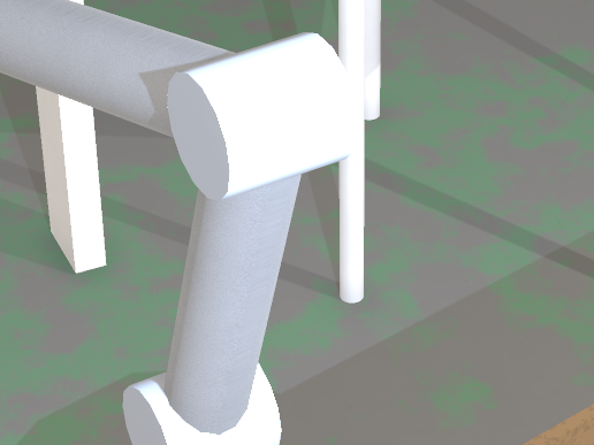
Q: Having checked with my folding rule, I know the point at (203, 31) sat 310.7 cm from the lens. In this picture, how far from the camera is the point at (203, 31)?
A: The distance from the camera to the point at (203, 31) is 310.7 cm.
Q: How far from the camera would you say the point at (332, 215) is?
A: The distance between the lens and the point at (332, 215) is 276.1 cm.
